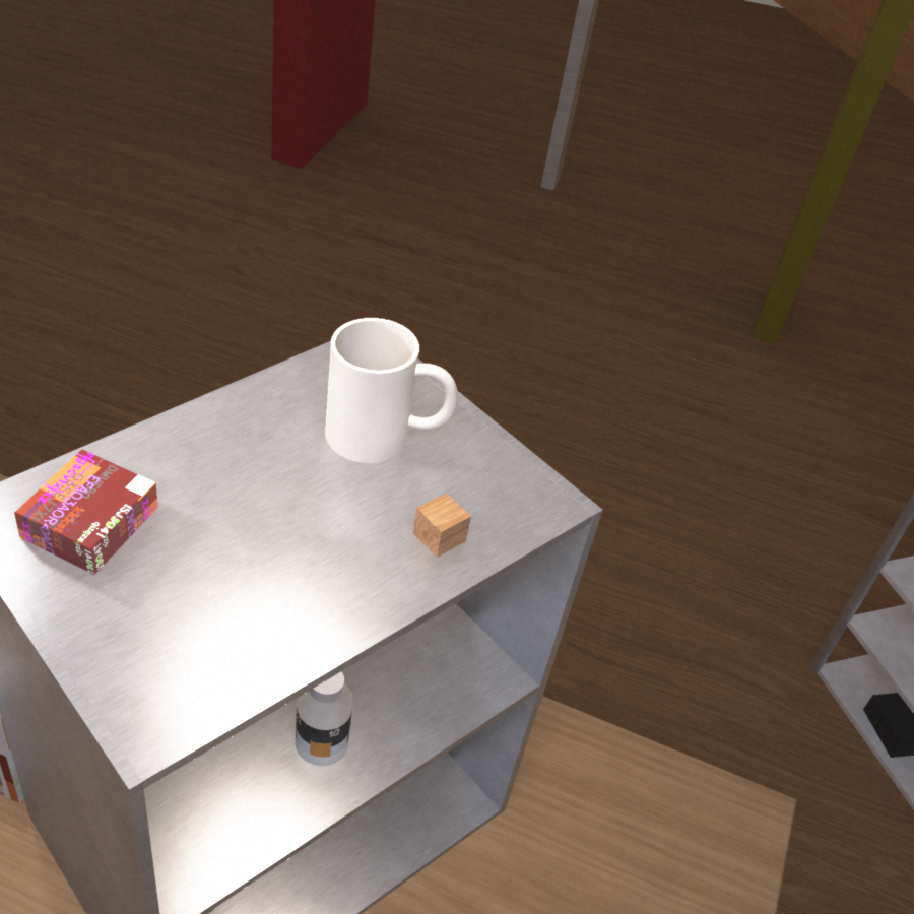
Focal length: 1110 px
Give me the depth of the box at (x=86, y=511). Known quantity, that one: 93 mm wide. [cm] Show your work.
Actual size = 9.3 cm (given)
Edge pixels: (48, 550), (124, 469)
Apparent size = sqrt((124 - 48)**2 + (550 - 469)**2) = 111 px
Depth = focal length * actual size / apparent size = 1110 * 9.3 / 111 = 93.0 cm
